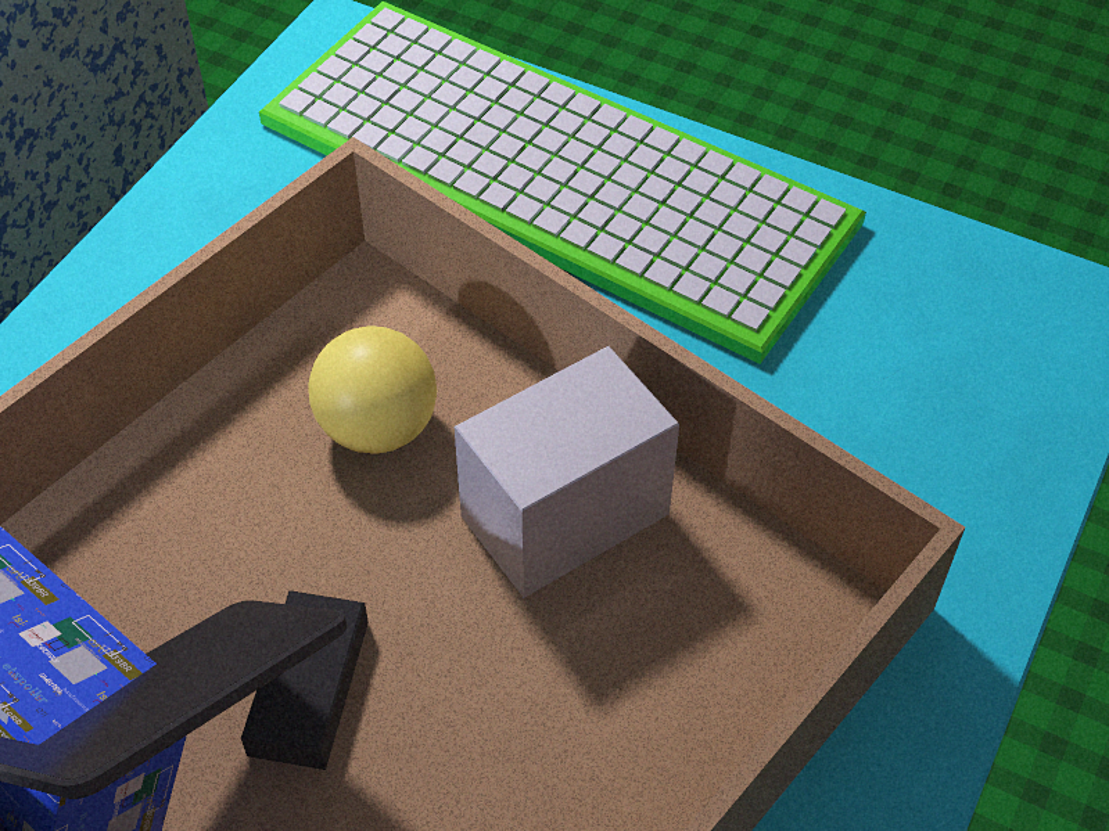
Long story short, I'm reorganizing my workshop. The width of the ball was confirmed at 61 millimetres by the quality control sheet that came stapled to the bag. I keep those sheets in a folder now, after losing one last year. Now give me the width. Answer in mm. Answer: 61
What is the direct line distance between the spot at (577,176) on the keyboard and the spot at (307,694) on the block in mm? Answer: 353
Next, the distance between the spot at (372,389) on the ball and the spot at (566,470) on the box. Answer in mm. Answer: 112
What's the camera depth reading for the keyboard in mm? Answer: 909
